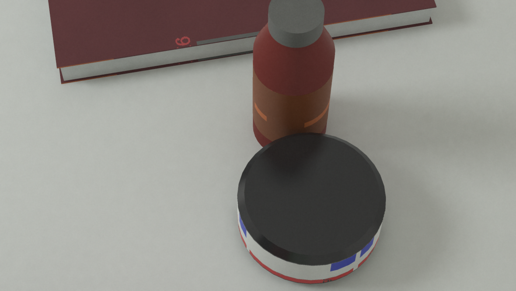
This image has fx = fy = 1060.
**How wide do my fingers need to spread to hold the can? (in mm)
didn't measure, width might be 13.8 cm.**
84 mm.

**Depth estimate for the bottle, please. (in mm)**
580 mm.

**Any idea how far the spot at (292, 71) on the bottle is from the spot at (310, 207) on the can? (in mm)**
79 mm.

